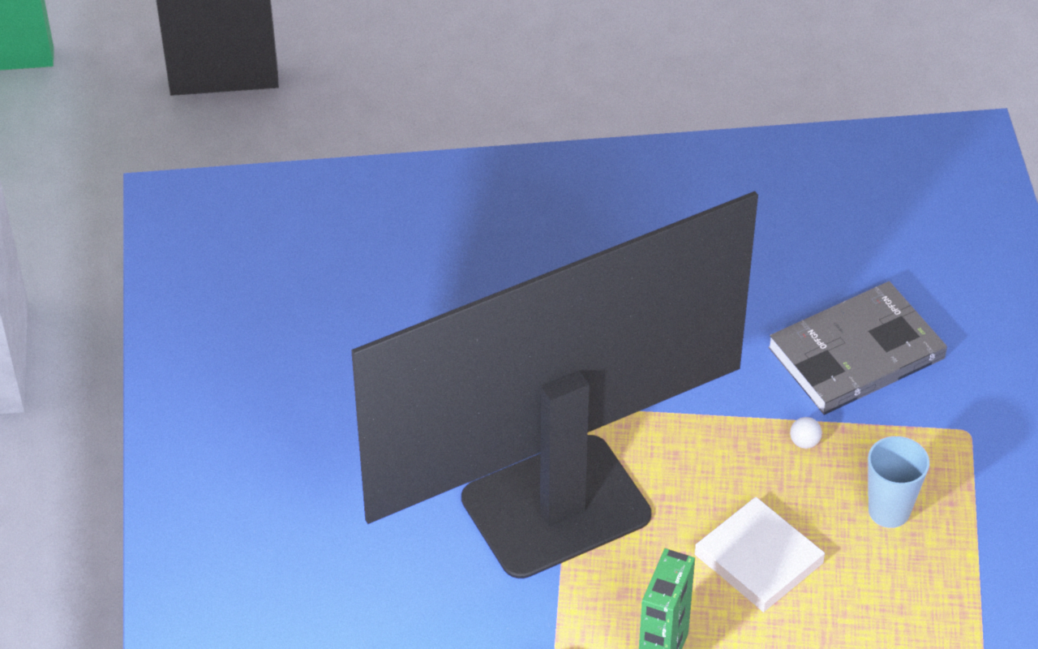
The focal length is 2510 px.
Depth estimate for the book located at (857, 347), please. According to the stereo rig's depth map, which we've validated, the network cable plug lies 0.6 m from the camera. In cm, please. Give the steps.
Real size ≈ 21.0 cm
Edges: (792, 377), (920, 317)
Apparent size = √((920 - 792)² + (377 - 317)²) = 141 px
Distance from the camera = focal length × real size / apparent size = 2510 × 21.0 / 141 = 373.8 cm
